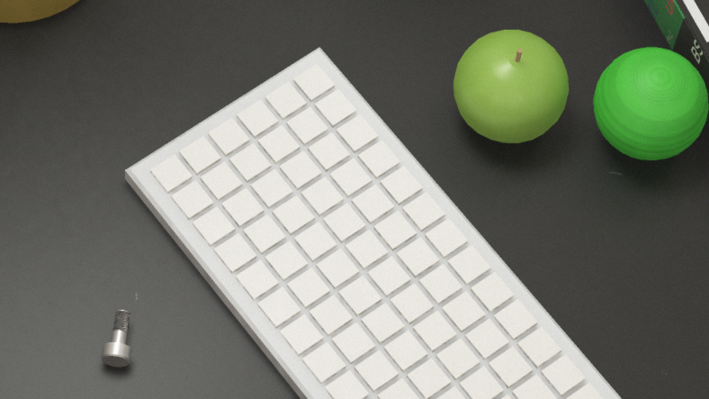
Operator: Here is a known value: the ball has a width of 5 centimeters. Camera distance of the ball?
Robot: approx. 123 centimeters
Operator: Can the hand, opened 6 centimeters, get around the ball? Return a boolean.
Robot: true
